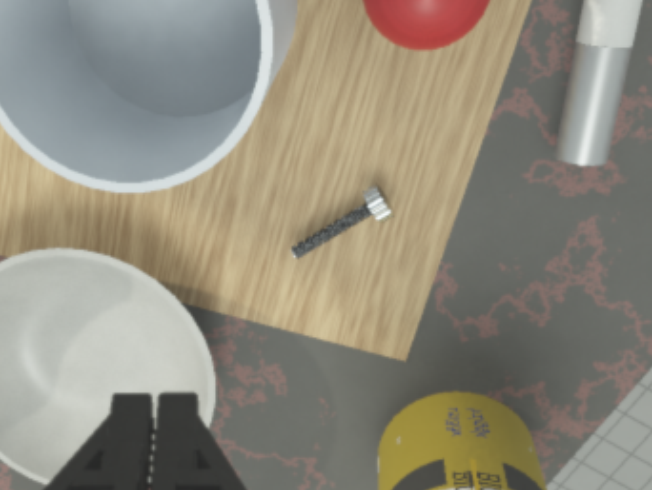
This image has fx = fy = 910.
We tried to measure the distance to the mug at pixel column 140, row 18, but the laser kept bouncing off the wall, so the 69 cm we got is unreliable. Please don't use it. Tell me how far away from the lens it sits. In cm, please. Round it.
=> 34 cm
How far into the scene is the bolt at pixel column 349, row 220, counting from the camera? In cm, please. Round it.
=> 35 cm
